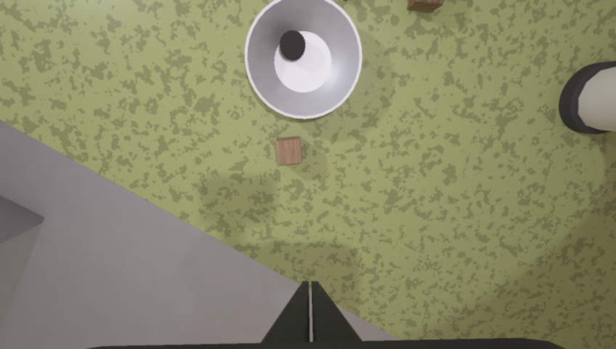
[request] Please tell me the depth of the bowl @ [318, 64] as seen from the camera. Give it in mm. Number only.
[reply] 345
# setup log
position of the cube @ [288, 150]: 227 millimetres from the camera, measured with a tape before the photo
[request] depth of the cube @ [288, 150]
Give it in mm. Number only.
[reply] 227
